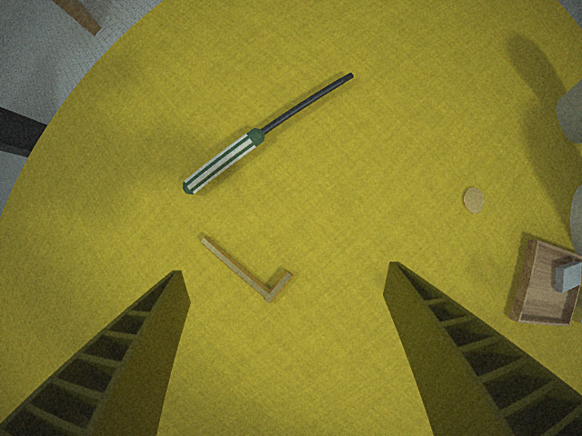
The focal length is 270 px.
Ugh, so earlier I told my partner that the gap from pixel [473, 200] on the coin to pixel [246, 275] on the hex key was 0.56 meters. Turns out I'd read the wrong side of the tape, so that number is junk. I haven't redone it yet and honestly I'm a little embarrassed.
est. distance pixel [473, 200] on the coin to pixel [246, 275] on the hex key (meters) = 0.18
